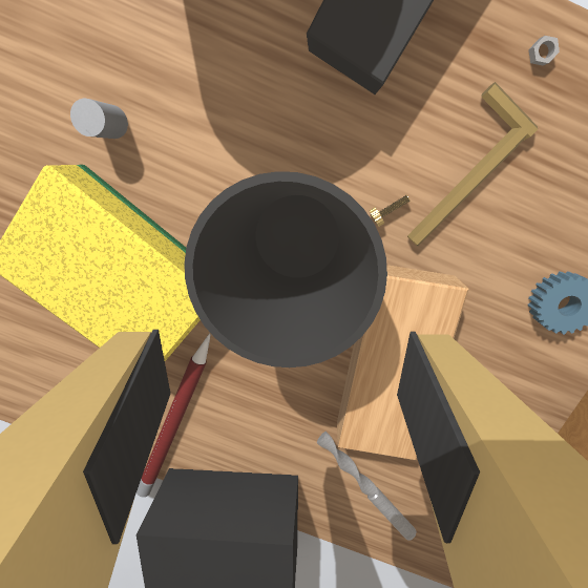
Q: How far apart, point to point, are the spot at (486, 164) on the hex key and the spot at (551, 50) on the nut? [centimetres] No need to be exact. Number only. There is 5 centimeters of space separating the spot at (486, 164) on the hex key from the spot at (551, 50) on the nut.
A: 5
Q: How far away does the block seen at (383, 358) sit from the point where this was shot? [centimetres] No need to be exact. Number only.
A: 20
